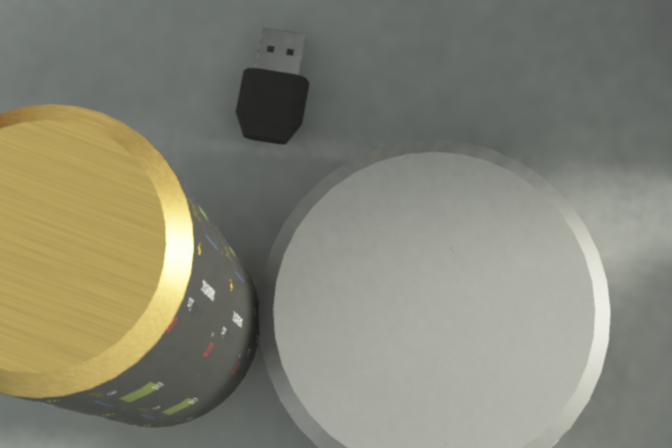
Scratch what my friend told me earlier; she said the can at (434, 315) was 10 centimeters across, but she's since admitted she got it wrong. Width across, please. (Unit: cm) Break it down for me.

Depth: about 37.1 cm
Edges: (309, 191), (557, 439)
Size in pixels = sqrt((557 - 309)^2 + (439 - 191)^2) = 351 px
Focal length: about 1540 px
True size = depth * size in pixels / focal length = 37.1 * 351 / 1540 = 8.5 cm
